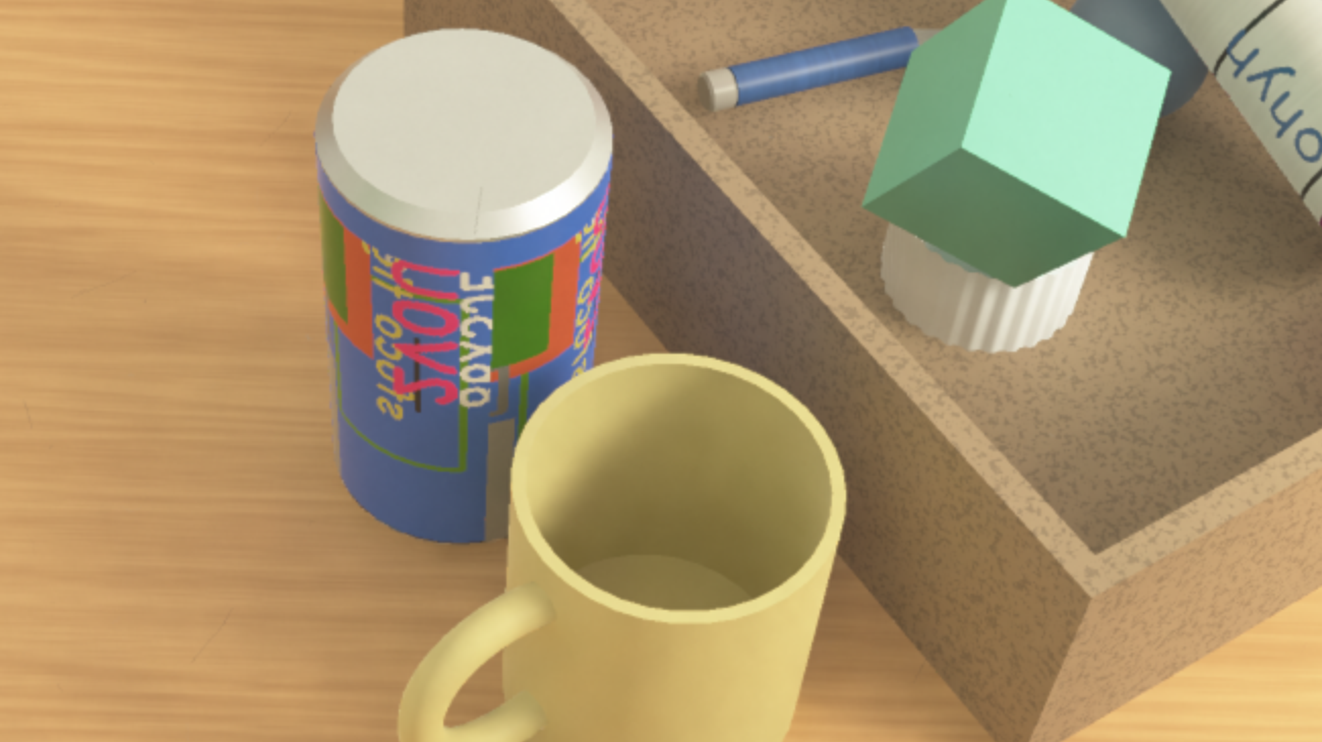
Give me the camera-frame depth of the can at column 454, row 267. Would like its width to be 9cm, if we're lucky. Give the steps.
Actual span ≈ 6.3 cm
Opposite edges: (324, 286), (598, 286)
Span in pixels = 598 - 324 = 274 px
Focal length ≈ 2140 px
Depth = focal length * actual span / span in pixels = 2140 * 6.3 / 274 = 49.2 cm
